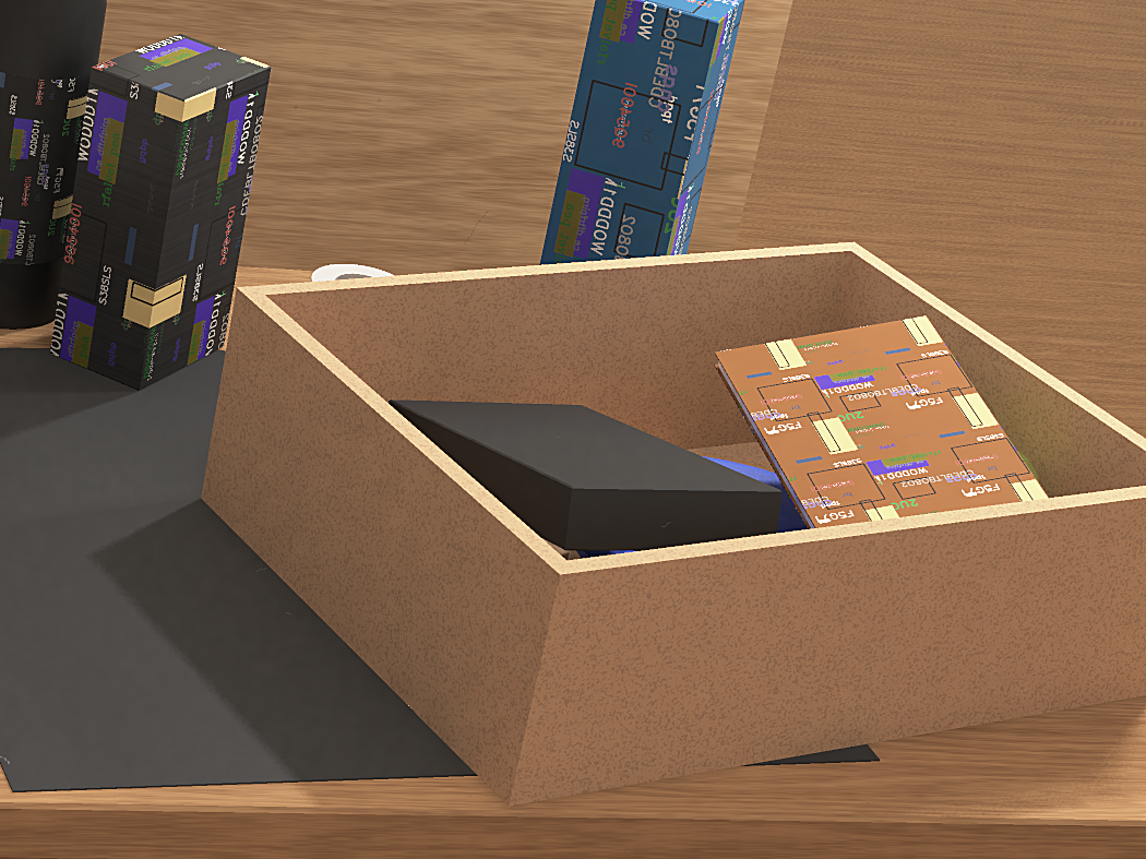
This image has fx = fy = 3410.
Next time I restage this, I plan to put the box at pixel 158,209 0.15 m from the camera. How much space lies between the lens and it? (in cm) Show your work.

Actual size ≈ 19.4 cm
Edges: (128, 386), (186, 36)
Size in pixels = √((186 − 128)² + (386 − 36)²) = 355 px
Depth = focal length × actual size ÷ size in pixels = 3410 × 19.4 ÷ 355 = 186.3 cm
